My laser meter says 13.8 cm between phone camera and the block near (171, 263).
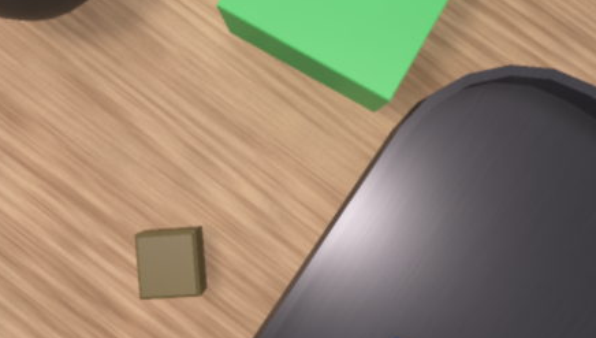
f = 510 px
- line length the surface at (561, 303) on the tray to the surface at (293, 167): 8.4 cm
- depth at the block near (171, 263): 13.8 cm
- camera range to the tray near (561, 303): 14.8 cm
